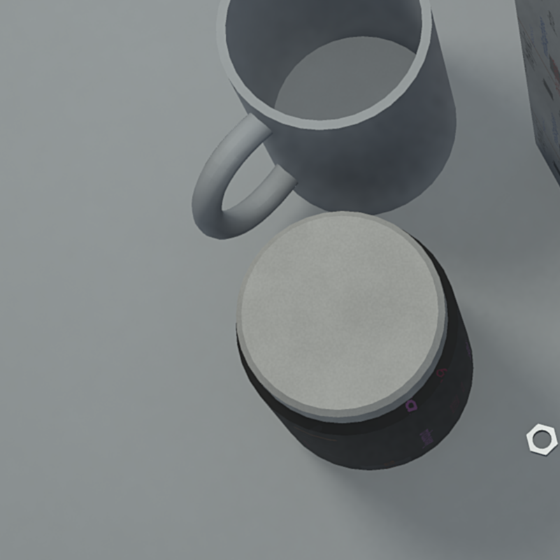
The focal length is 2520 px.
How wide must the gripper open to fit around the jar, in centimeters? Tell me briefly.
roughly 7 centimeters

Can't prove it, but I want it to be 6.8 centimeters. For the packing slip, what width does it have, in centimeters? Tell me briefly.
Around 7 centimeters across.

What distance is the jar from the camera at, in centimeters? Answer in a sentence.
It's 78.3 centimeters away.

